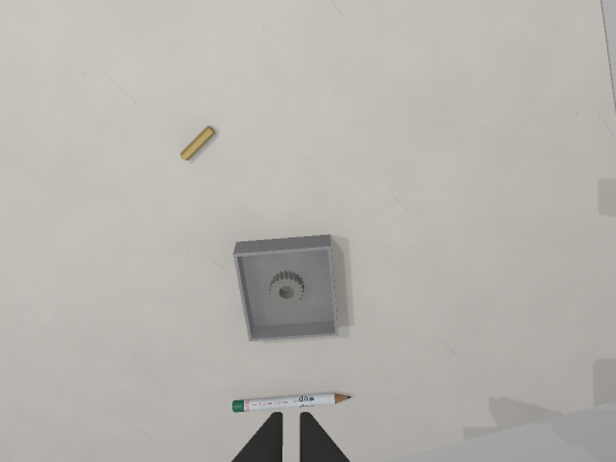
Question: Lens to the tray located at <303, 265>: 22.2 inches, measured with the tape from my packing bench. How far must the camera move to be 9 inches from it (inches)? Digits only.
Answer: 13.2

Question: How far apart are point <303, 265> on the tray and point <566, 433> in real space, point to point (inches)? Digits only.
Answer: 72.5

